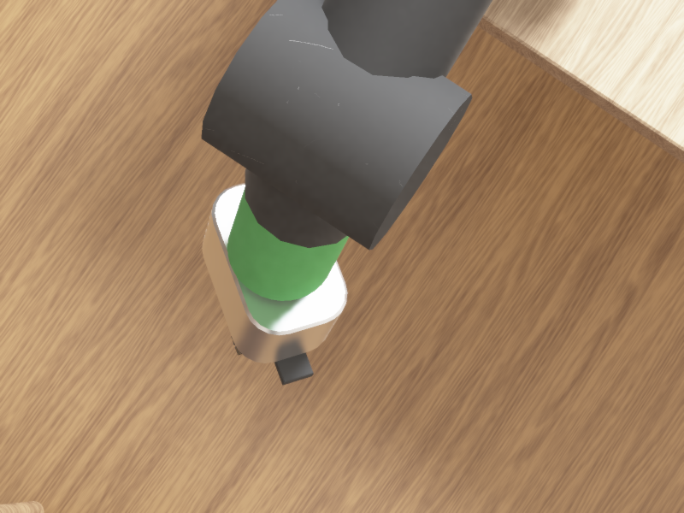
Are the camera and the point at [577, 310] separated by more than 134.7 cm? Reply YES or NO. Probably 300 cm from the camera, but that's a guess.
YES.
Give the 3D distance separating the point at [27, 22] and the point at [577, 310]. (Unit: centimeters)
86.7 cm.
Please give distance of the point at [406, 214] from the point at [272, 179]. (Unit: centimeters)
134.6 cm.
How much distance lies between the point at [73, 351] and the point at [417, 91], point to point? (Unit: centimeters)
140.2 cm.
